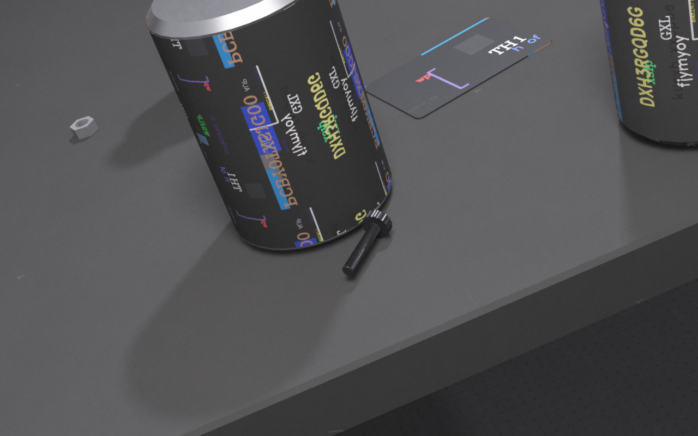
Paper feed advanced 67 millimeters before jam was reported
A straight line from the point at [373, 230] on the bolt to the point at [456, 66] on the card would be 142 millimeters long.
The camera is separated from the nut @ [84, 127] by 574 millimeters.
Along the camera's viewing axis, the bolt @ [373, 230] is 413 millimeters out.
